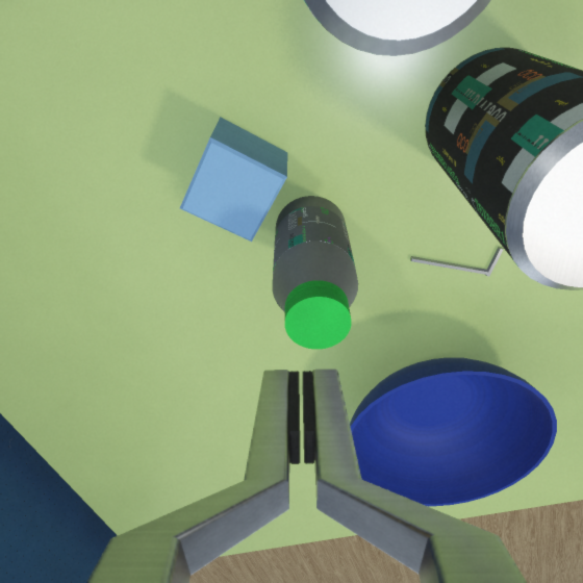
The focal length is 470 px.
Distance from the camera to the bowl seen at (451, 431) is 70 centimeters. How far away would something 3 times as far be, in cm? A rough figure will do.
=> 210 centimeters
